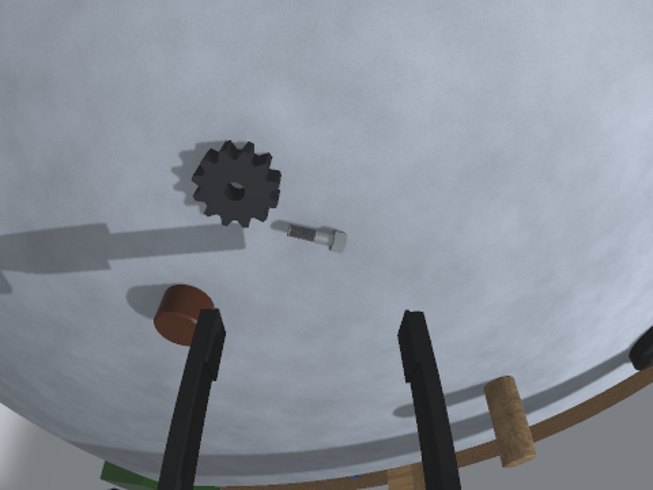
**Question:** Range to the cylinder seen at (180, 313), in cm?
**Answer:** Approx. 16.6 cm.

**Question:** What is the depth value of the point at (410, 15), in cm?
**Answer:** Approx. 10 cm.

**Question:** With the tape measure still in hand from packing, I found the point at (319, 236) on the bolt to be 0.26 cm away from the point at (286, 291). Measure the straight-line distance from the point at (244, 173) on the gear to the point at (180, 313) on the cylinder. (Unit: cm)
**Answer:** Approx. 8.6 cm.

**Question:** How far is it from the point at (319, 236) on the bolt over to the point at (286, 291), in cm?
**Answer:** Roughly 4.8 cm. The 0.26 cm figure must have the wrong number or unit.

